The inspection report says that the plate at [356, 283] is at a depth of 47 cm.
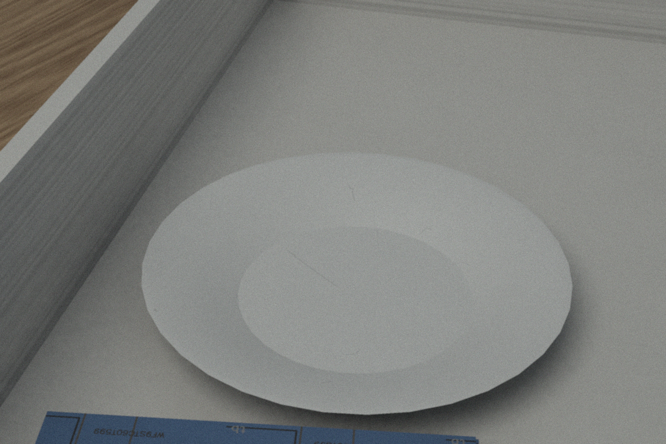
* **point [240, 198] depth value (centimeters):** 49.9
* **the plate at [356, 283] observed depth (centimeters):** 47
